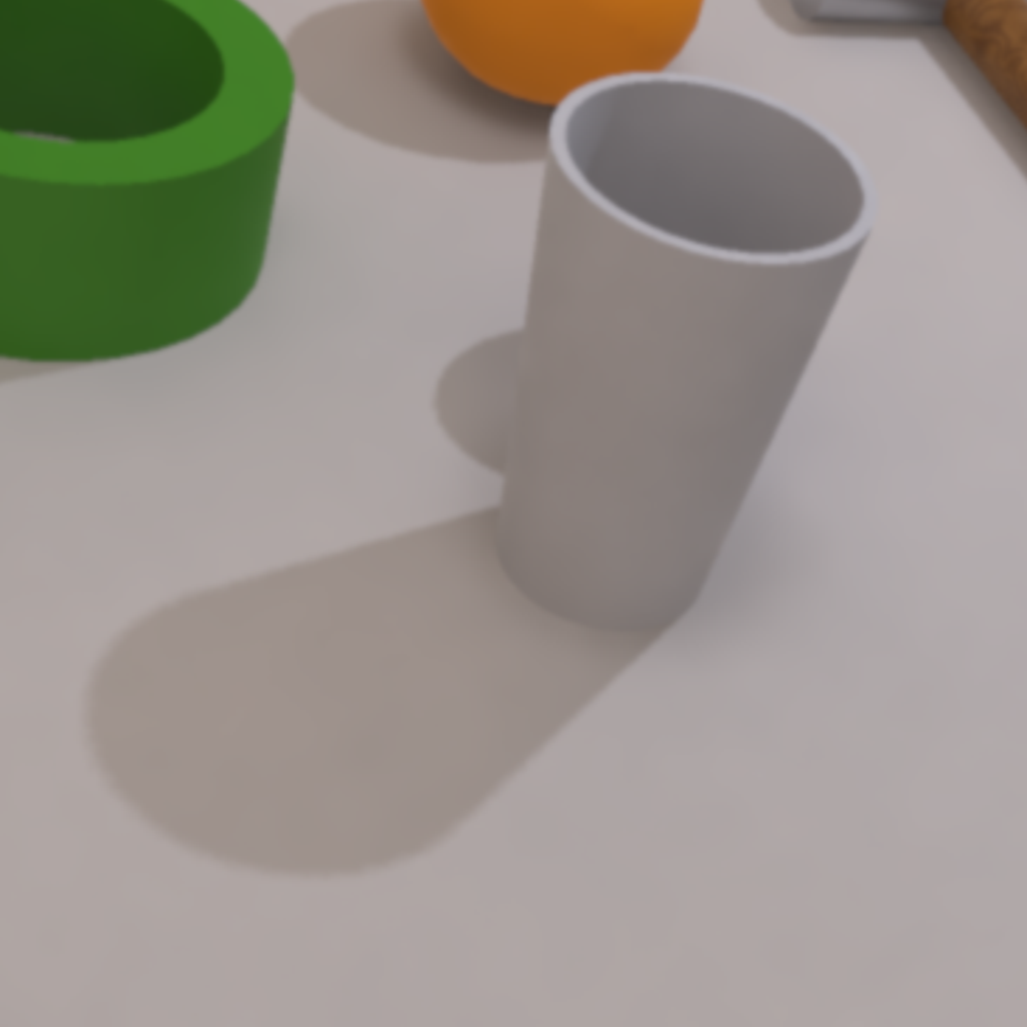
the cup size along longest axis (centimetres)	11.7
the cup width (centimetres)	5.7
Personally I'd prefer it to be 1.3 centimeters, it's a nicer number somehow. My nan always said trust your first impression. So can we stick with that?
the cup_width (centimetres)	5.7
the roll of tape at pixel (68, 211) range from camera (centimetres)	55
